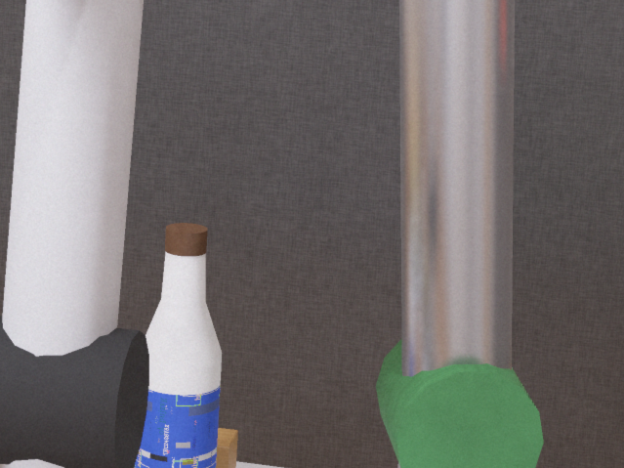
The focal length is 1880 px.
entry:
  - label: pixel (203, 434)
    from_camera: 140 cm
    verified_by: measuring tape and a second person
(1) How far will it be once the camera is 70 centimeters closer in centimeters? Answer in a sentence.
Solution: That comes to 70 centimeters.
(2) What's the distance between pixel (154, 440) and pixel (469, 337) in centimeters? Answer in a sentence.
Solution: I get 25.9 centimeters.
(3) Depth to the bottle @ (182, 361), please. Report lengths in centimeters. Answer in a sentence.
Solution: The camera is 137.8 centimeters from the bottle @ (182, 361).
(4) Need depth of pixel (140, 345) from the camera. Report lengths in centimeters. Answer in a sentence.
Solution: The depth is 113.6 centimeters.
